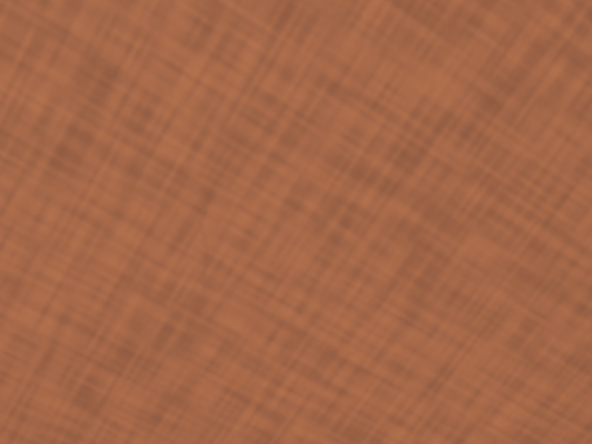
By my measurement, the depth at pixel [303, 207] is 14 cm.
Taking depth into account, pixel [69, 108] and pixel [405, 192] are 6 cm apart.
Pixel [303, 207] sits 14 cm from the camera.
